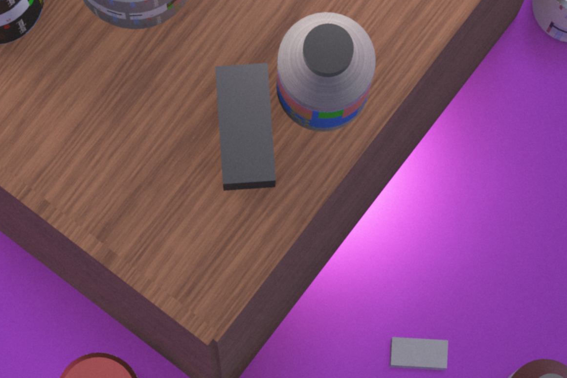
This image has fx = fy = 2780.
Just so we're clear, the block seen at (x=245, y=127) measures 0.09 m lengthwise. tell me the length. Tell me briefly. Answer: The true length of the block seen at (x=245, y=127), not its pixel size, is 0.09 m.
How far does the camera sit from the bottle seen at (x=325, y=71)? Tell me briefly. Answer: Relative to the camera, the bottle seen at (x=325, y=71) sits at a depth of 1.91 m.
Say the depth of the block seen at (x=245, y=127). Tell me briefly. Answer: The block seen at (x=245, y=127) has a depth from the camera of 2.01 m.
